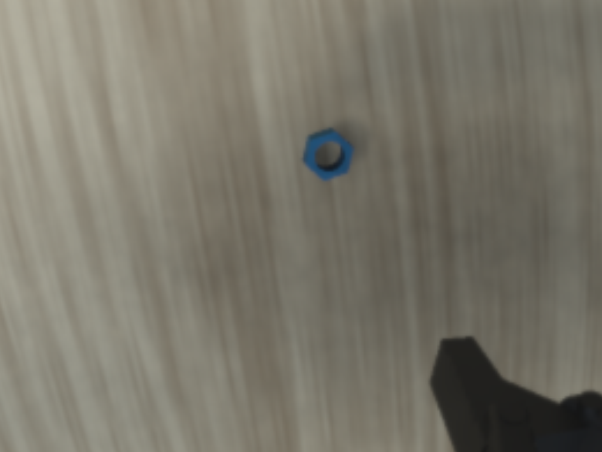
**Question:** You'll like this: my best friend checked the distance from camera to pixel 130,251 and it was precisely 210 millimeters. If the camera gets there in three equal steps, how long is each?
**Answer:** 70 millimeters

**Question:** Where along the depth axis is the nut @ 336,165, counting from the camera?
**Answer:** 206 millimeters

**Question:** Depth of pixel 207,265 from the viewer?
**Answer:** 215 millimeters

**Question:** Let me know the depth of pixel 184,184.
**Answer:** 205 millimeters

